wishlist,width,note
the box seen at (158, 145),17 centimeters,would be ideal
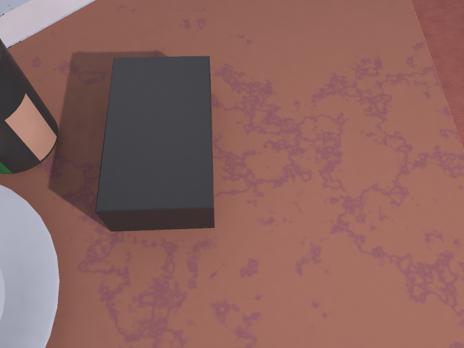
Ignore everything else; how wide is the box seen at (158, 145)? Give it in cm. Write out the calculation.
Depth ≈ 29.5 cm
Opposite edges: (103, 144), (211, 142)
Size in the image = √((211 - 103)² + (144 - 142)²) = 108 px
Focal length ≈ 390 px
Physical size = depth · size in the image / focal length = 29.5 · 108 / 390 = 8.2 cm
